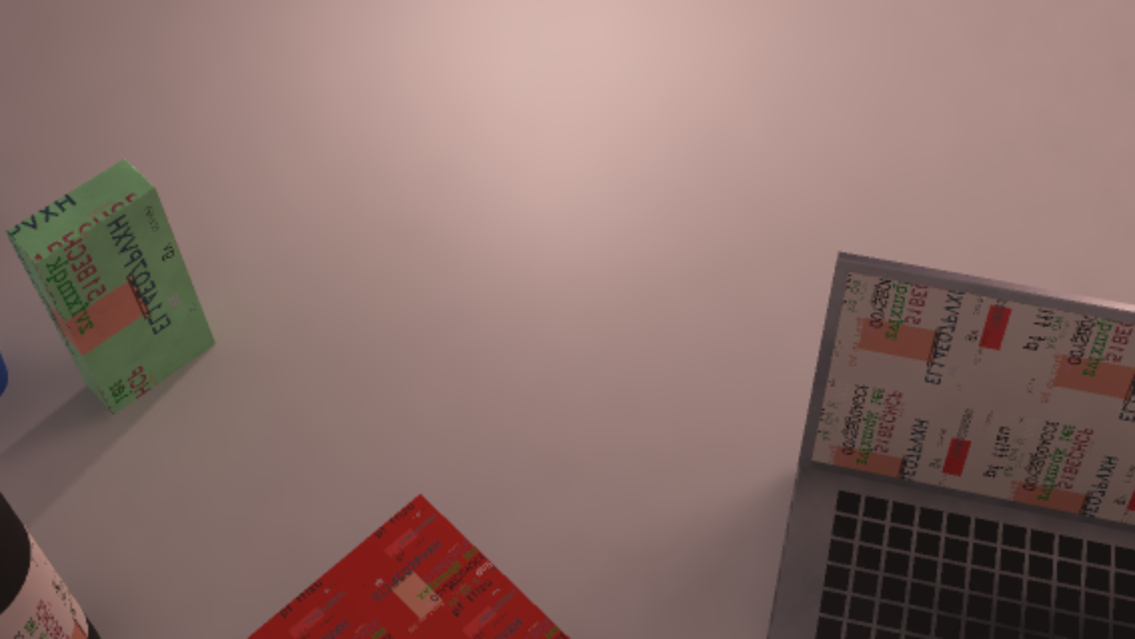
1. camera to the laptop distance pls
I'd say 102.5 centimetres.
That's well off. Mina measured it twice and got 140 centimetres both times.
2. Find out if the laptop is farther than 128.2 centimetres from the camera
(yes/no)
Yes.
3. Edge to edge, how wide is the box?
12.6 centimetres
